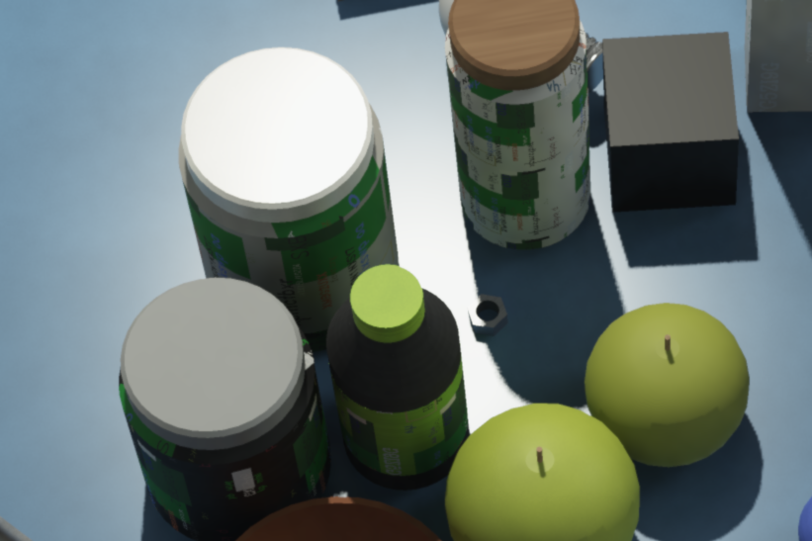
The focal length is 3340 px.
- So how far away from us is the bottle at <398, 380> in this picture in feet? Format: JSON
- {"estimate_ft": 4.6}
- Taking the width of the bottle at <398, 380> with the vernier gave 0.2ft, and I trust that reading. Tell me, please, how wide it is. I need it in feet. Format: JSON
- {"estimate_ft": 0.2}
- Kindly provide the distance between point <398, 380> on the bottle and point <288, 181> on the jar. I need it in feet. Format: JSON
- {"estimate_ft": 0.3}
